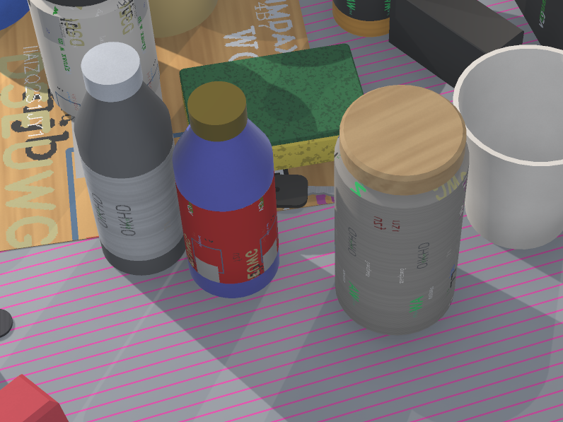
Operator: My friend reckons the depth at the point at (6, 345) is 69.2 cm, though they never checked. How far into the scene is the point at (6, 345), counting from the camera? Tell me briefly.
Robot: About 78.5 cm from the camera.
